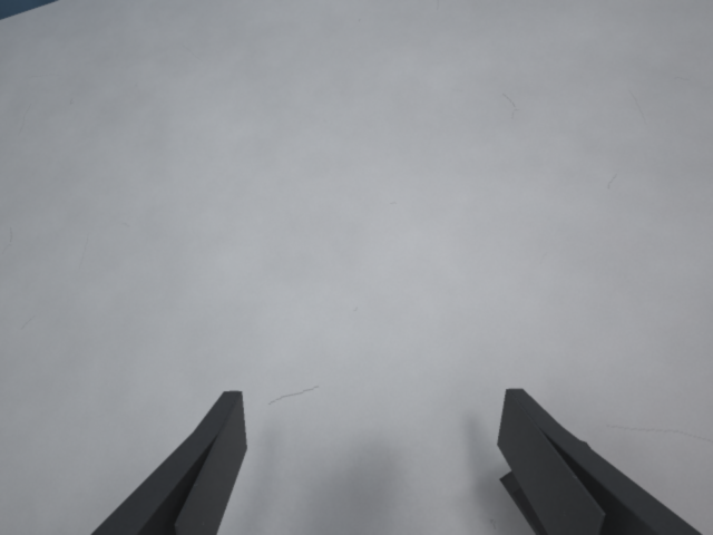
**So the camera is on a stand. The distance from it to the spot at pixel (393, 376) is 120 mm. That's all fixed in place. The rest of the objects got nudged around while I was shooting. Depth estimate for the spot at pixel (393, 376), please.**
120 mm

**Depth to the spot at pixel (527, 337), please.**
117 mm

